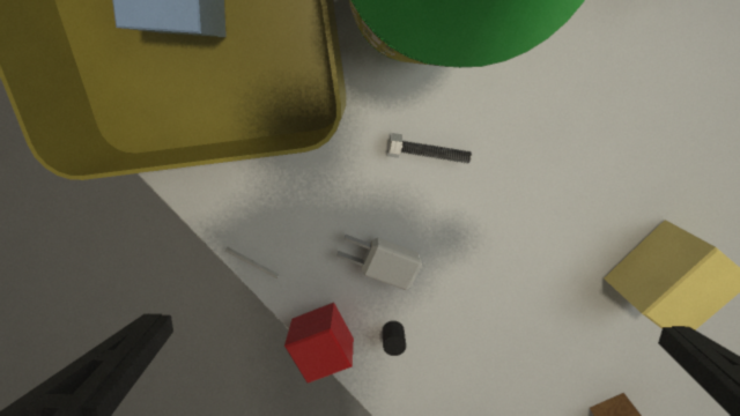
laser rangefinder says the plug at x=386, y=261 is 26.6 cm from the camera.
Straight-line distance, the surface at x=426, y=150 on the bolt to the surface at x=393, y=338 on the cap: 12.7 cm.
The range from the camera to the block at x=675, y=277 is 24.3 cm.
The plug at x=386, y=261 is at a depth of 26.6 cm.
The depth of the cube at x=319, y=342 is 26.5 cm.
